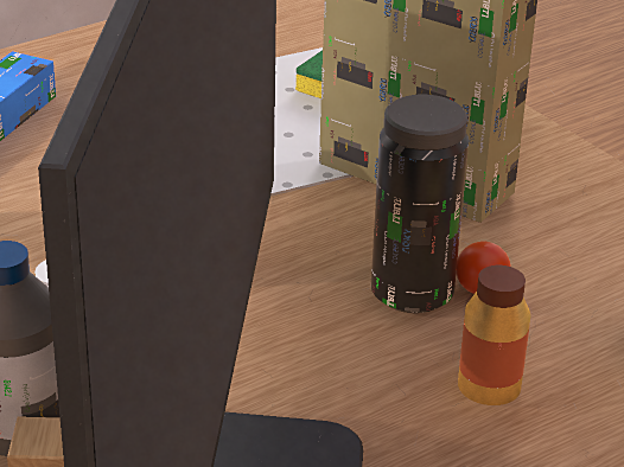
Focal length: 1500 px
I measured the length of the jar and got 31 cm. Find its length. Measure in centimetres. 31 cm
